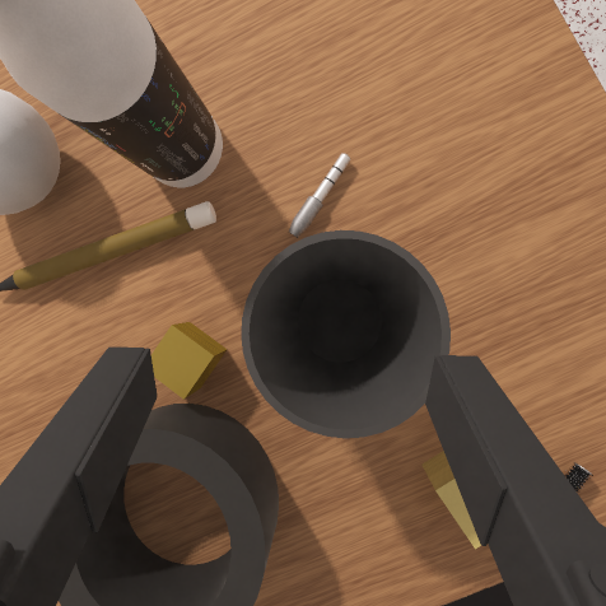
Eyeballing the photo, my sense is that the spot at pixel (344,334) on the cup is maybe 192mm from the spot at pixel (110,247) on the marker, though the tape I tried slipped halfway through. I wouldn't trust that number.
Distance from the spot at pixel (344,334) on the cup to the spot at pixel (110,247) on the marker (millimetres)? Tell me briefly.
141mm or so.
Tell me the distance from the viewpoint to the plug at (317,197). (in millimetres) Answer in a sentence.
Its depth is about 229mm.
